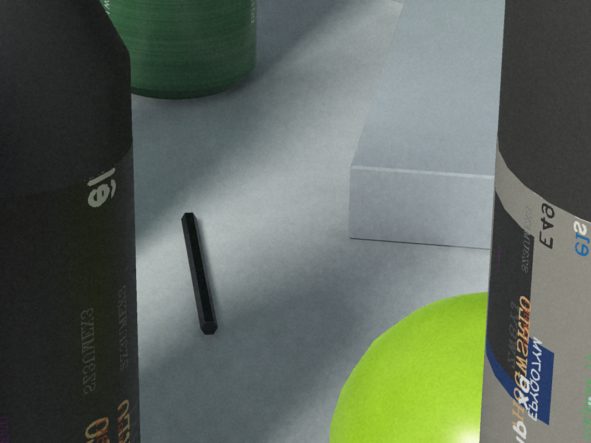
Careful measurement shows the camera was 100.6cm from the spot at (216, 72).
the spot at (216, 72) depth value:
100.6cm
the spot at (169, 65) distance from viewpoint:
99.8cm
